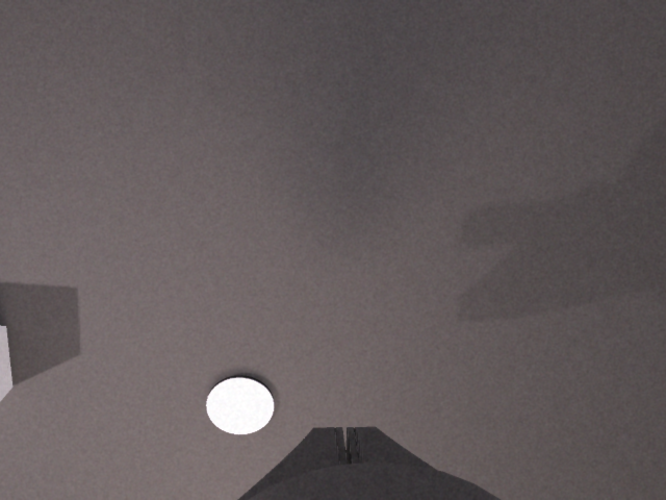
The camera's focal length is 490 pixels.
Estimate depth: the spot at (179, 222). 6.2 inches
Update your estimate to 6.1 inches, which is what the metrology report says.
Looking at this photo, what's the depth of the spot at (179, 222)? 6.1 inches
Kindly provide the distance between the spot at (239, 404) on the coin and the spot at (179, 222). 2.8 inches
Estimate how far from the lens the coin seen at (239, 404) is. 7 inches
